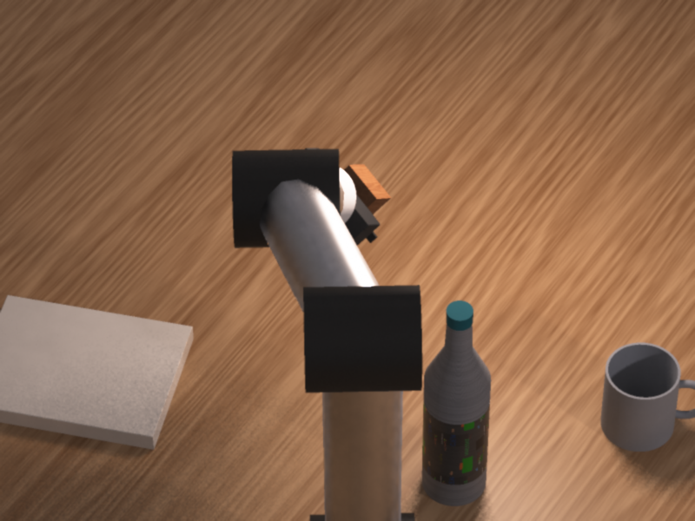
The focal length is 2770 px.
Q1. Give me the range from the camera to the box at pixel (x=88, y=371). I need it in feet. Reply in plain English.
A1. About 11 feet from the camera.

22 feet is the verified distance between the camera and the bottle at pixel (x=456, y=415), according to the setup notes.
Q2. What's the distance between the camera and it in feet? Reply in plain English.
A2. According to the information above, 22 feet.

